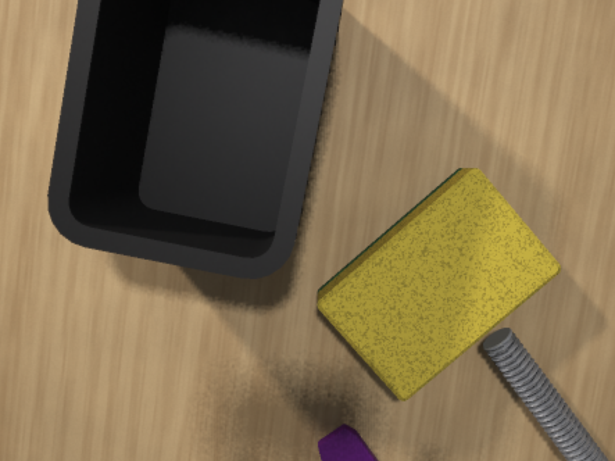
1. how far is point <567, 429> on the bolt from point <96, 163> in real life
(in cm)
Roughly 23.1 cm.
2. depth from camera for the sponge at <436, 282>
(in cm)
Roughly 25.9 cm.
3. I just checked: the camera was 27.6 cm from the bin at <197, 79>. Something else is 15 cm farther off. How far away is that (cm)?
42.6 cm.
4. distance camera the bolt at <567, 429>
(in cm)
Roughly 27.5 cm.
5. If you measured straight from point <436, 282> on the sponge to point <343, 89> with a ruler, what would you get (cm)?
Roughly 9.7 cm.
